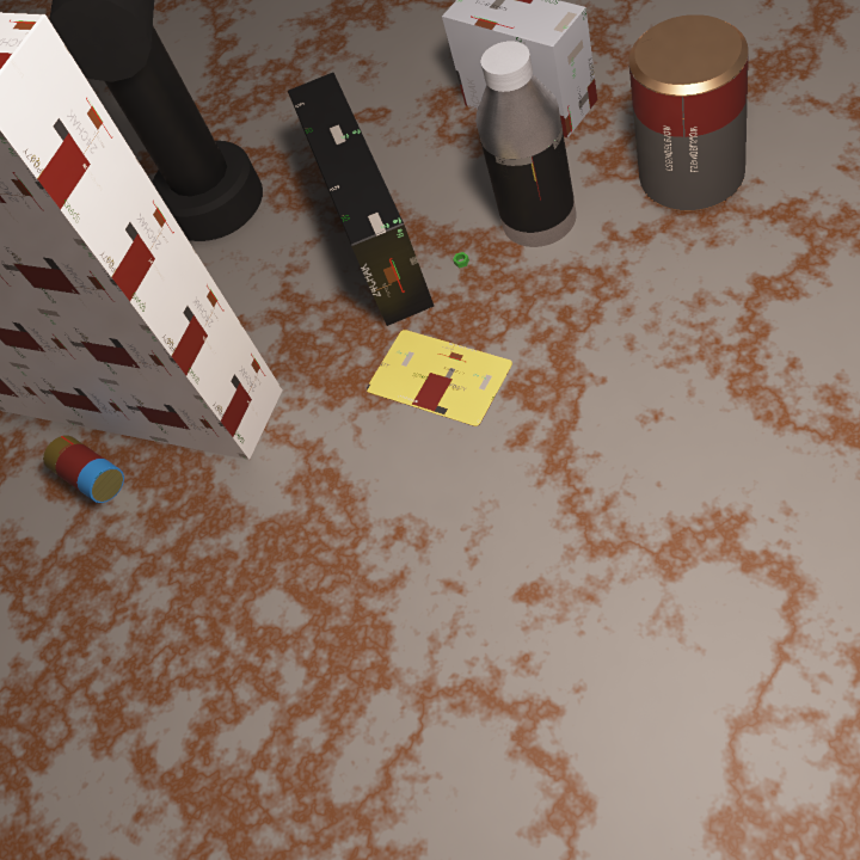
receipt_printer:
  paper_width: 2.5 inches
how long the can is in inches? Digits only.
4.9
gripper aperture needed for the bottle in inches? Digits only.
2
